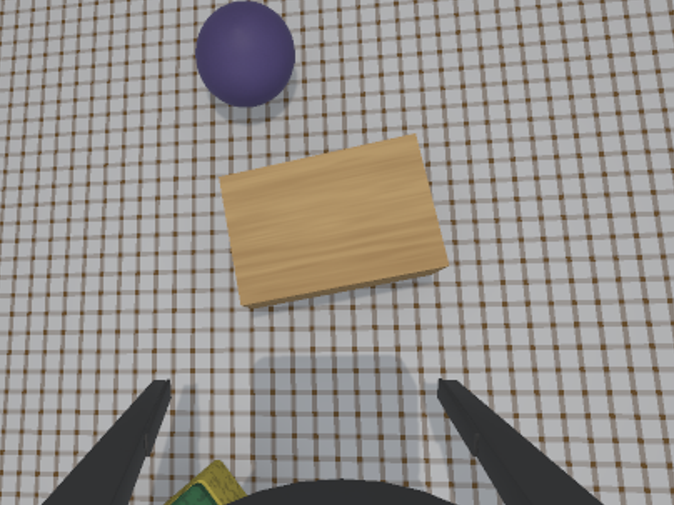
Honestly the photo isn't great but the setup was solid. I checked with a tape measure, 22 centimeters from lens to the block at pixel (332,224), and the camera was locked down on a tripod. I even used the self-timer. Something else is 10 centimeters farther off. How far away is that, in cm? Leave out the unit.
32
